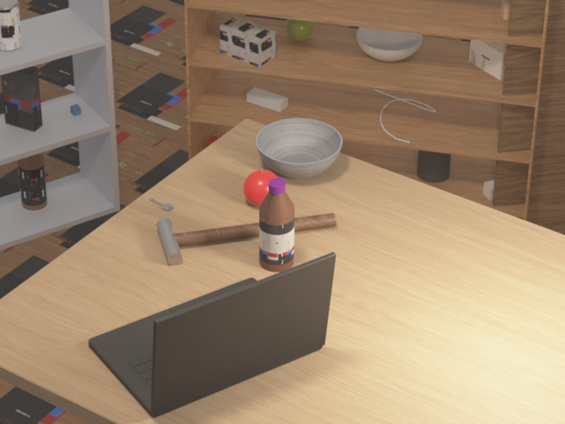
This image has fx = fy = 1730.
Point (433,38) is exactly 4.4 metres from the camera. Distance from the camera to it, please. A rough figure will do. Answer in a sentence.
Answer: It's 4.4 metres, as stated.
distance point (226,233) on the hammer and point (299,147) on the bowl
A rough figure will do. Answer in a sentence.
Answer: I get 0.3 metres.
